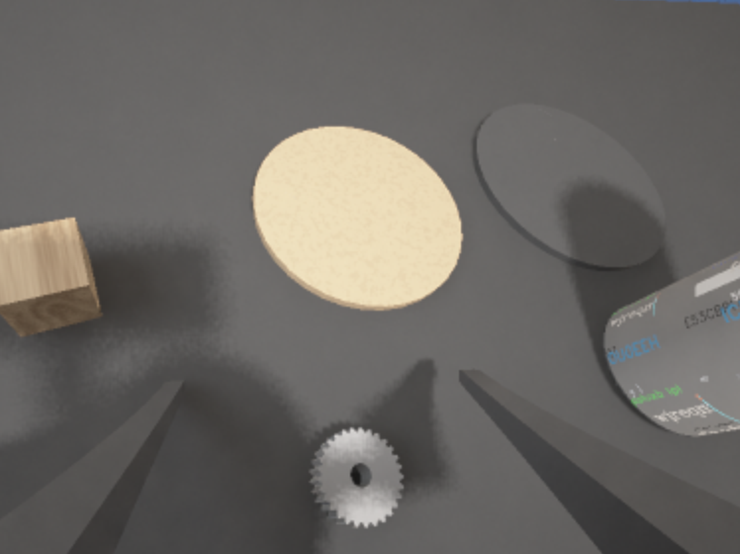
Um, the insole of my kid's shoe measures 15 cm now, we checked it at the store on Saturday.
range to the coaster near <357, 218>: 19 cm.
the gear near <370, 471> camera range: 14.1 cm.
